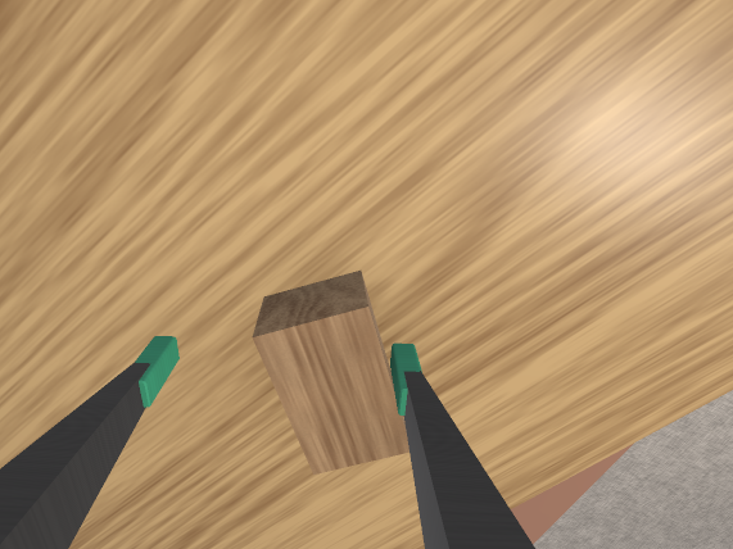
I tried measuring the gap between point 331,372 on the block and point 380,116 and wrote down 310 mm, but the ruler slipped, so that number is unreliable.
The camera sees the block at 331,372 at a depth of 139 mm.
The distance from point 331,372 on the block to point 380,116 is 90 mm.
